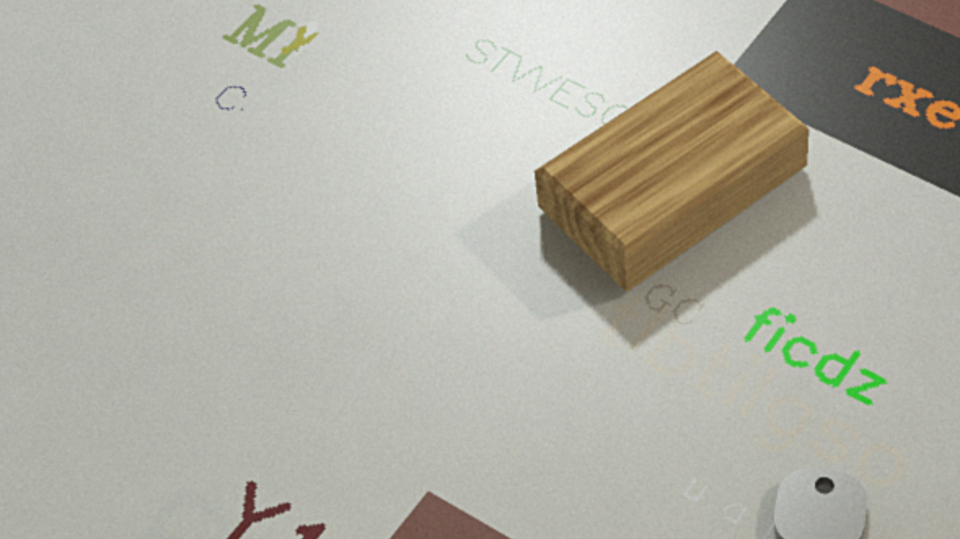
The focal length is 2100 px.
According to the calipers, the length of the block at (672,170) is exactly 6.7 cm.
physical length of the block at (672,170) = 6.7 cm.
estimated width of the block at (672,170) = 4.1 cm.
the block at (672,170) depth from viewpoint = 56.3 cm.
